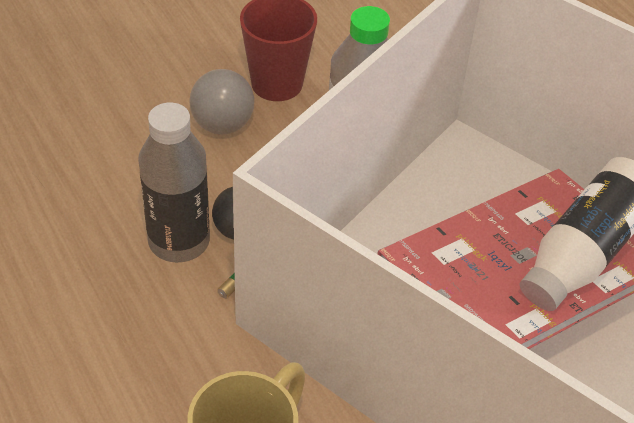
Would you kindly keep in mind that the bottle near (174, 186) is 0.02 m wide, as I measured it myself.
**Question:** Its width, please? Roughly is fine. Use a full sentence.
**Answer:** The width of the bottle near (174, 186) is 0.02 m.

